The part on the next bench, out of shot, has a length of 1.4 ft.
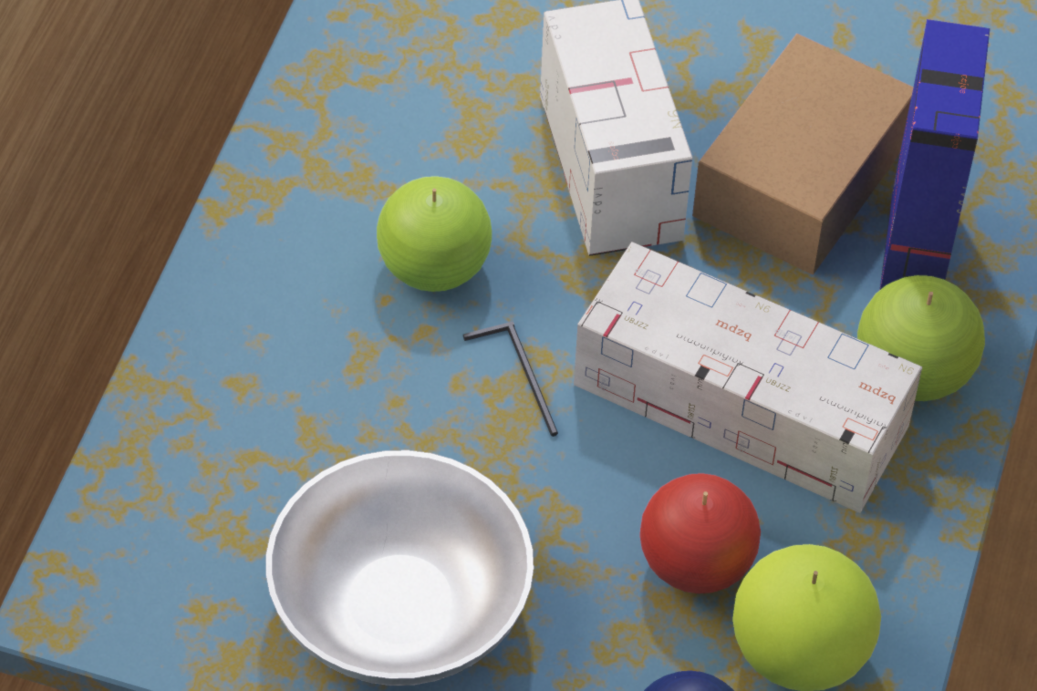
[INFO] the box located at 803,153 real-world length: 0.5 ft
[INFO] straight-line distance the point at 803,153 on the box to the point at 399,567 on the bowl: 1.2 ft
